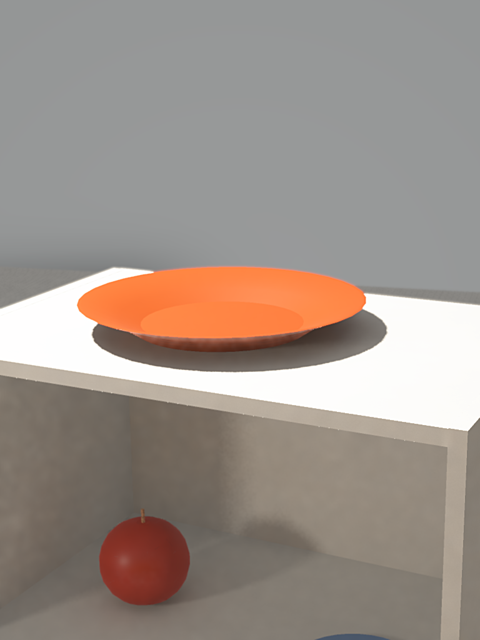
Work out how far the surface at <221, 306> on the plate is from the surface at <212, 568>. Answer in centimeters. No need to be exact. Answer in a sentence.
I get 22 cm.
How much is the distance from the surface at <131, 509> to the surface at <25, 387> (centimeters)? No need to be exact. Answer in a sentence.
It's about 20 cm.
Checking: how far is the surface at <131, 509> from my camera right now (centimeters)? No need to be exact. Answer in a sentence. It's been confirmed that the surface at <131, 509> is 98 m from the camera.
It looks closer to 98 cm, so I'd double-check that 98 m.
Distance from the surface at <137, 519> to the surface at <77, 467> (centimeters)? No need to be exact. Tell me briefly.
Approximately 9 cm.
